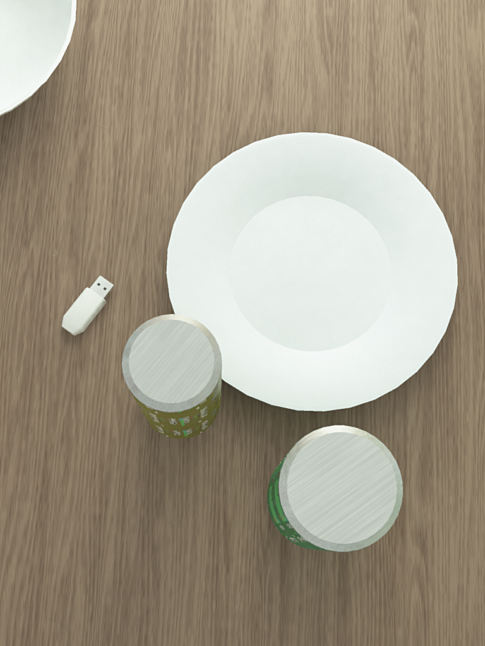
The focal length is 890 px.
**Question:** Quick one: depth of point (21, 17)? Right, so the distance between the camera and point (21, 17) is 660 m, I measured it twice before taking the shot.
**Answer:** 660 m can't be right. It looks like about 660 millimetres.

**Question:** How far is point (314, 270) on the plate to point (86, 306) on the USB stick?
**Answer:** about 158 millimetres

